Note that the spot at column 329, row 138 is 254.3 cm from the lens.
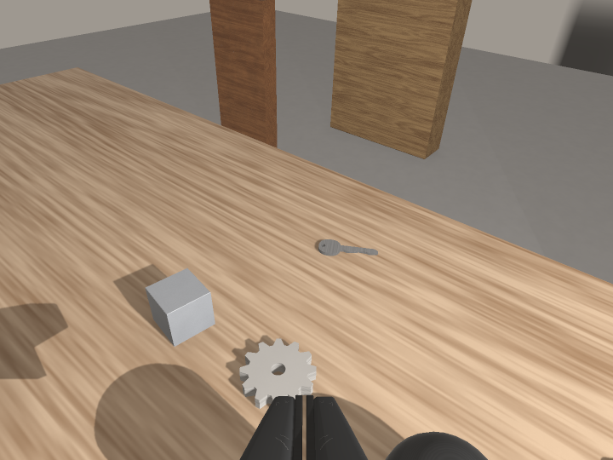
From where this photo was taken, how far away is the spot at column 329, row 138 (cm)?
254.3

